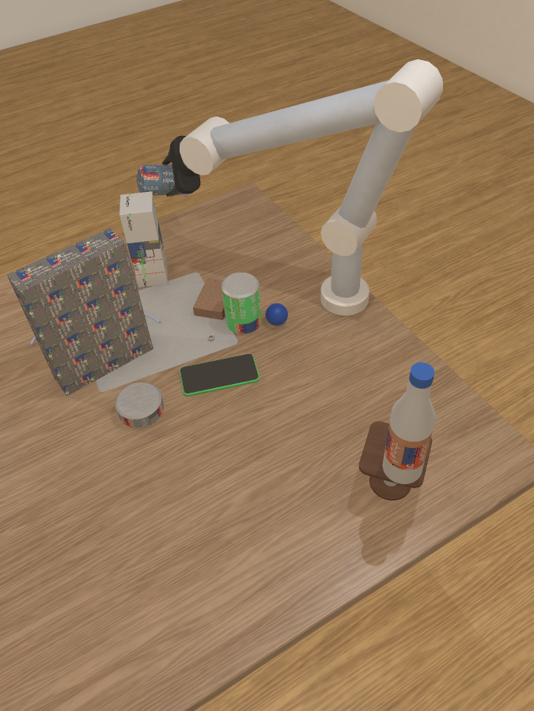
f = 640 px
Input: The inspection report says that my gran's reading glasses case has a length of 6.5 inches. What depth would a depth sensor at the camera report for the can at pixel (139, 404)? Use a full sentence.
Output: The z-distance from the camera to the can at pixel (139, 404) is 45.9 inches.
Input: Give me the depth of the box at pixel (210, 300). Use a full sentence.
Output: Measured from the camera, the box at pixel (210, 300) is 53.2 inches away.
